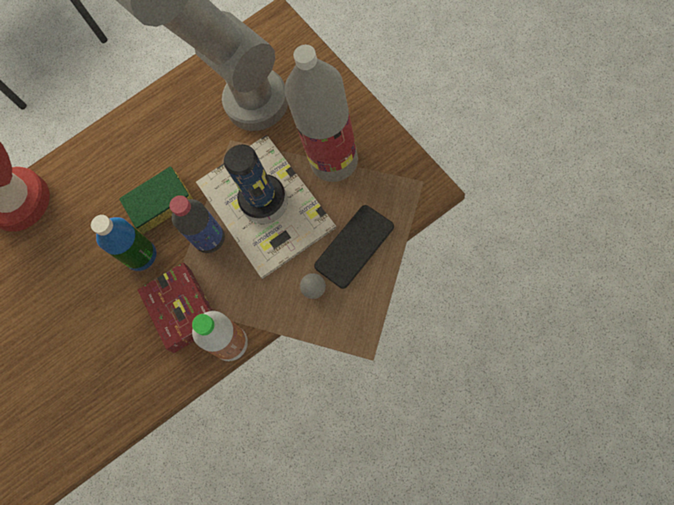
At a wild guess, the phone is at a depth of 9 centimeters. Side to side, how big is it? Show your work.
Distance from the camera ≈ 108.6 cm
Edge pixels: (339, 233), (369, 258)
Size in pixels = √((369 - 339)² + (258 - 233)²) = 39 px
Focal length ≈ 630 px
Actual size = distance from the camera · size in pixels / focal length = 108.6 · 39 / 630 = 6.7 cm
